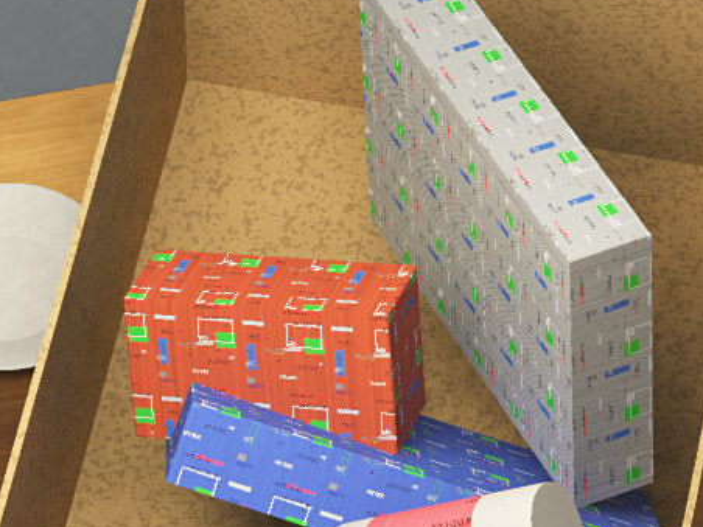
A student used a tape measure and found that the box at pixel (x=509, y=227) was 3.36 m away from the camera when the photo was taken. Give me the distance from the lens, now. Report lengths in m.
3.36 m.
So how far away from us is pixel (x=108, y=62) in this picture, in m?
4.72 m.
